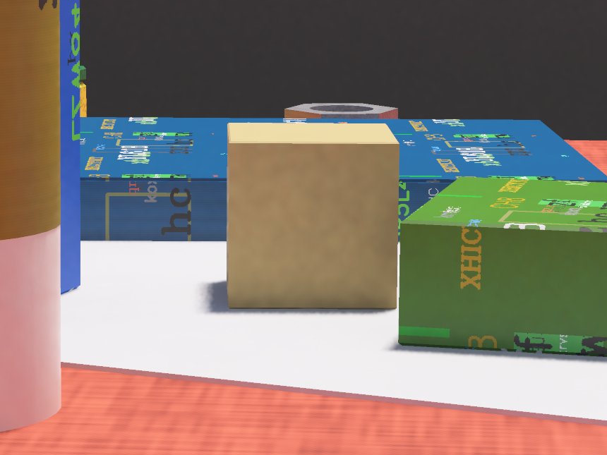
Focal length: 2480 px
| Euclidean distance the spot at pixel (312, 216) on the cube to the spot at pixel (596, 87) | 62.7 centimeters |
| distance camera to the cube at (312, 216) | 63.9 centimeters |
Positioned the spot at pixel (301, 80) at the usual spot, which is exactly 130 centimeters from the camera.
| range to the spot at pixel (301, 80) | 130 centimeters |
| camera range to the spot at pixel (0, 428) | 52.9 centimeters |
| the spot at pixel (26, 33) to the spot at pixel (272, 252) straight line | 15.7 centimeters |
